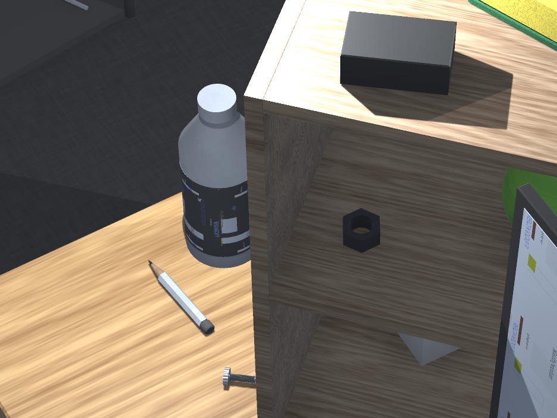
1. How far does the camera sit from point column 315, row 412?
The depth of point column 315, row 412 is 149.5 cm.
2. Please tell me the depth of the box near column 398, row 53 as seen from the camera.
The z-distance from the camera to the box near column 398, row 53 is 117.1 cm.
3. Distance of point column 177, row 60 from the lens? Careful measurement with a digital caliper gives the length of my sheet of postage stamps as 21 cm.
The depth at point column 177, row 60 is 279.4 cm.
